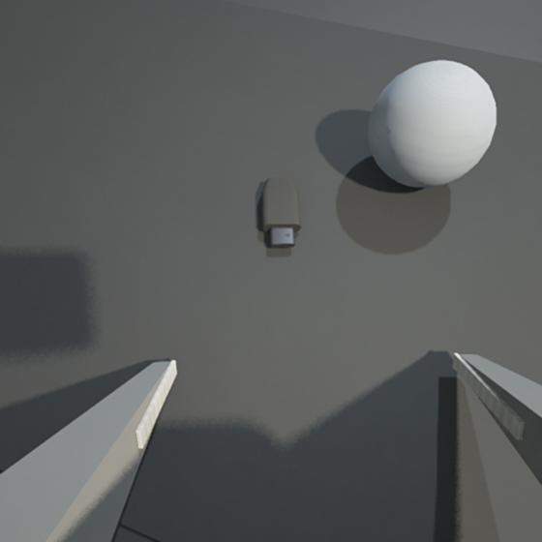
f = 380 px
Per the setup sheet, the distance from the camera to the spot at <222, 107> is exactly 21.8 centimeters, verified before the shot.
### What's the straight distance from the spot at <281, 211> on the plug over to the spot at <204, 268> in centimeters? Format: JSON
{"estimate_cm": 4.2}

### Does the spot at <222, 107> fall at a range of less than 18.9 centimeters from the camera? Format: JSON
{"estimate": false}

